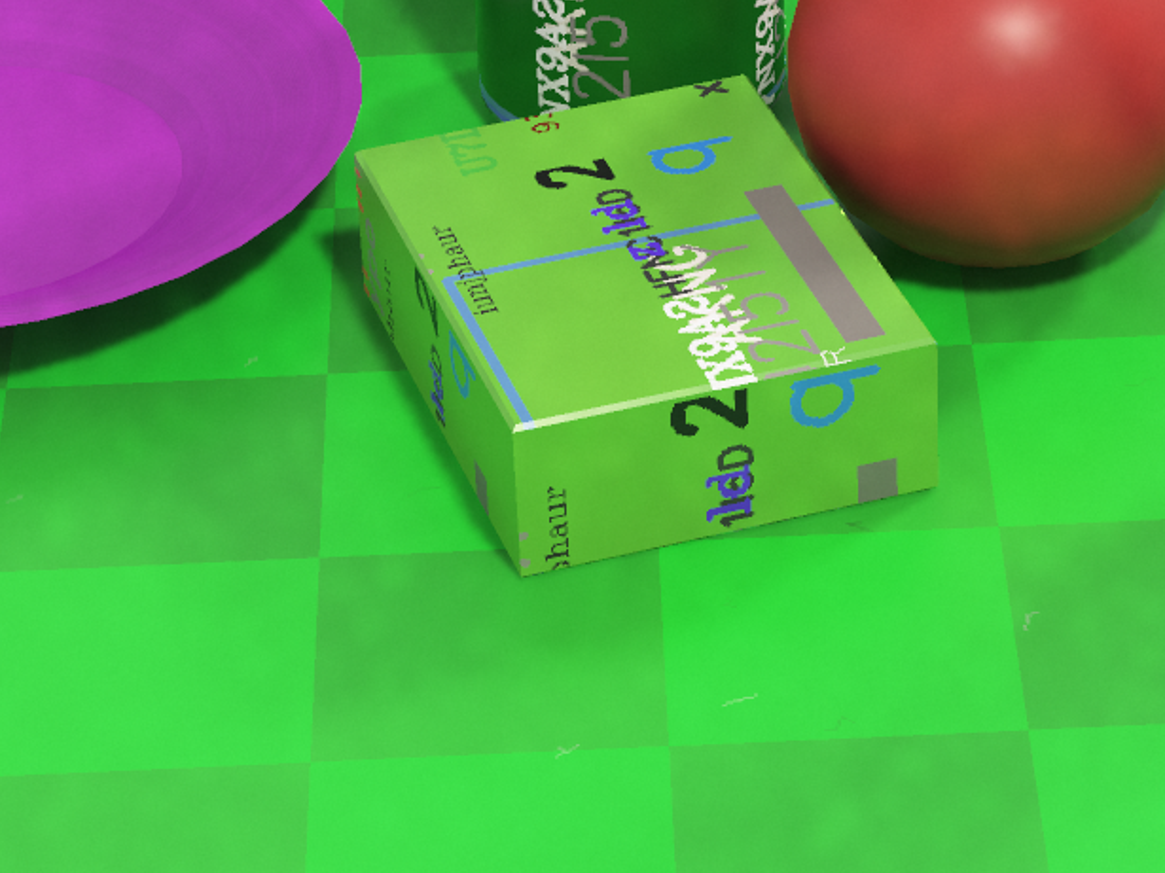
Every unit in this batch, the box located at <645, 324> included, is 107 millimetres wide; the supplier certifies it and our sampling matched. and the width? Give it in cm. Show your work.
Physical span = 10.7 cm (your figure)
So the width is 10.7 cm.
